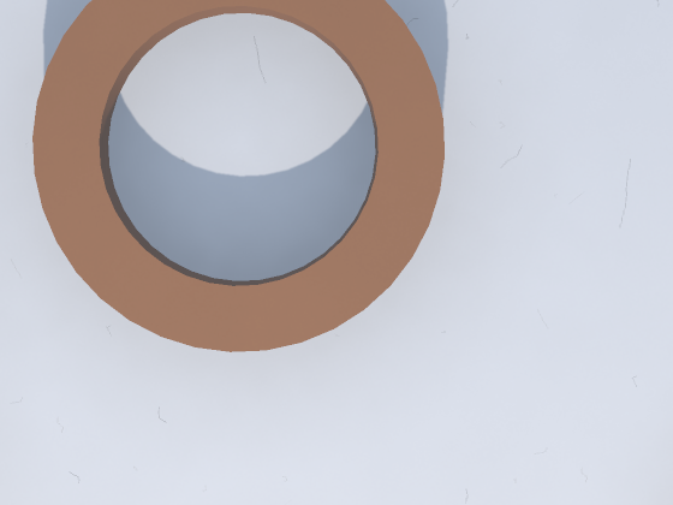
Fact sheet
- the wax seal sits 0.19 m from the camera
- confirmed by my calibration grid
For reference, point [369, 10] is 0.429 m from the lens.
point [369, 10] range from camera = 0.429 m
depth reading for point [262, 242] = 0.45 m
